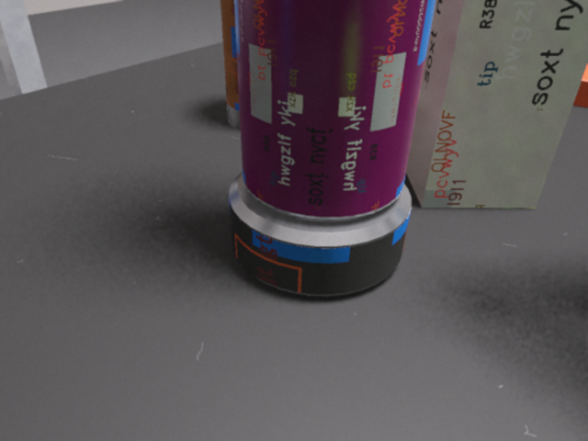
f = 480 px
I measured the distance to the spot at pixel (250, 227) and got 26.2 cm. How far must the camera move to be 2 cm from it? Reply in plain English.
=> Going by the figure you gave, it's 24.2 cm.
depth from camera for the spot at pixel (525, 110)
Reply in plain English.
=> The depth of the spot at pixel (525, 110) is 31.3 cm.
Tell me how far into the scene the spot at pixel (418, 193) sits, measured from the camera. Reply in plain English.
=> The distance between the lens and the spot at pixel (418, 193) is 36.3 cm.
